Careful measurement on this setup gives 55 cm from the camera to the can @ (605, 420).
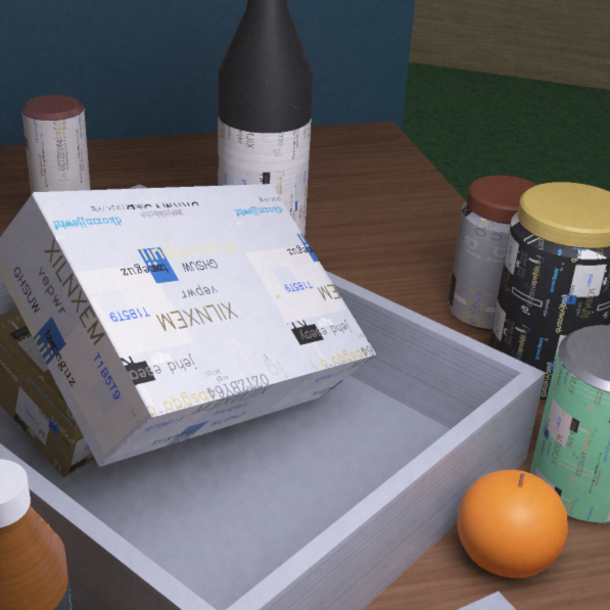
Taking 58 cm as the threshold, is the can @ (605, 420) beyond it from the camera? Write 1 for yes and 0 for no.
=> 0
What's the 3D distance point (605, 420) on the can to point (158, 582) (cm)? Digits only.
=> 26.2
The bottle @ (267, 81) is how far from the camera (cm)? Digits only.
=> 70.5
